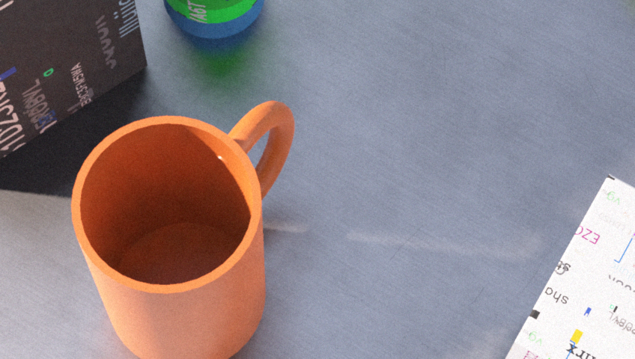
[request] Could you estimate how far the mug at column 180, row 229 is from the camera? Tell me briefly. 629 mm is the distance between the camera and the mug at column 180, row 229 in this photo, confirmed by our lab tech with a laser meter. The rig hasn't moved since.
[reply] Measured from the camera, the mug at column 180, row 229 is 629 mm away.
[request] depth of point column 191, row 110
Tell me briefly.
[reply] The camera is separated from point column 191, row 110 by 654 mm.
